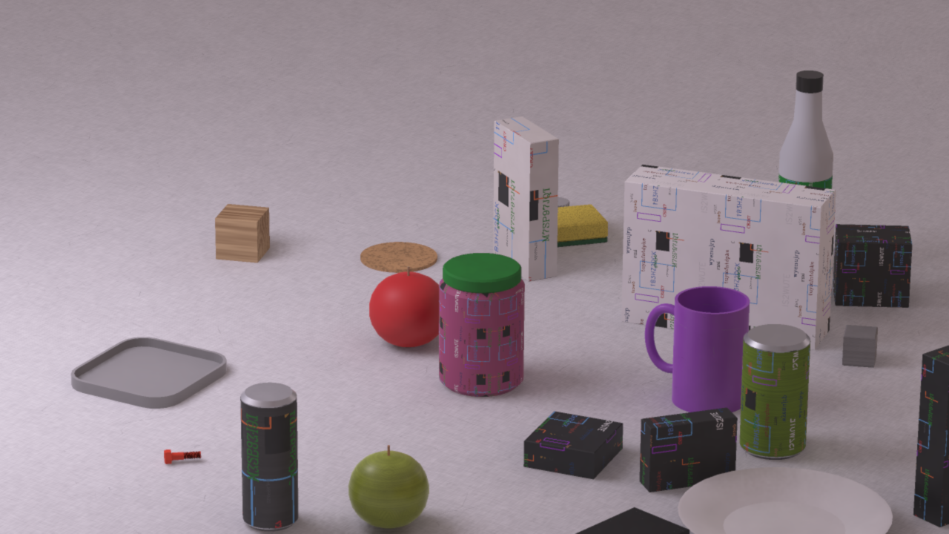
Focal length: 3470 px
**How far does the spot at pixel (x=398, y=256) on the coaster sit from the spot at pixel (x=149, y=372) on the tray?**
about 1.4 ft

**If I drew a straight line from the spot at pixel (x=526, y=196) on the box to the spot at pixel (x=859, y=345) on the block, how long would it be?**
about 1.4 ft

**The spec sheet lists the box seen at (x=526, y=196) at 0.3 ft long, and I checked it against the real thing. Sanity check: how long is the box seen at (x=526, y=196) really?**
0.3 ft

